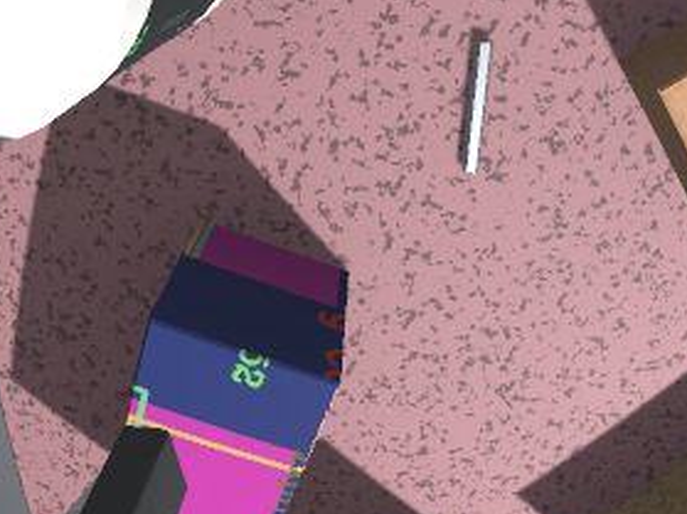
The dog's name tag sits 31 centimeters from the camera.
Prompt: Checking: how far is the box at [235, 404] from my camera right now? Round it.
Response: Approximately 18 centimeters.

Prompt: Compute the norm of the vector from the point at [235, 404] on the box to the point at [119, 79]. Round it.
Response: ~10 centimeters

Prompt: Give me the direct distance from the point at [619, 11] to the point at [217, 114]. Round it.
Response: About 11 centimeters apart.

